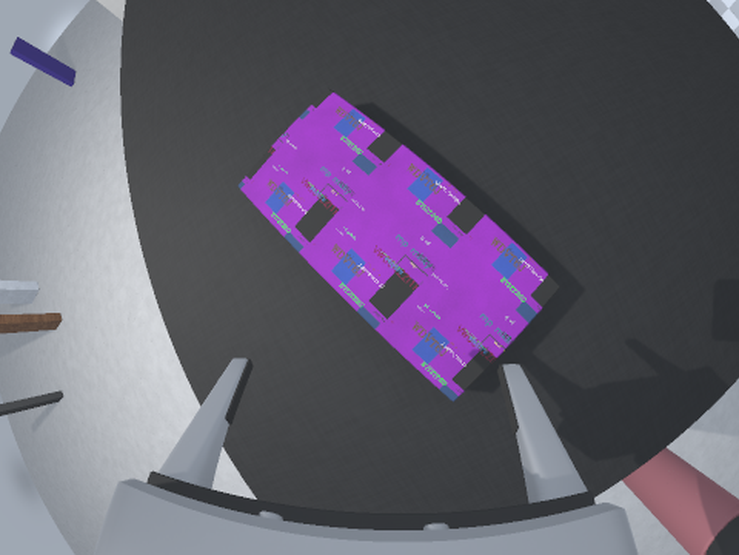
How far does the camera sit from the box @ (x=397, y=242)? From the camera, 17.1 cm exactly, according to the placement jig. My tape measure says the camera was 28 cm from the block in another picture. 17.1 cm
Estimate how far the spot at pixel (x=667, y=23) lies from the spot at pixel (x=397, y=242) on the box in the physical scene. Roughly 34.2 cm
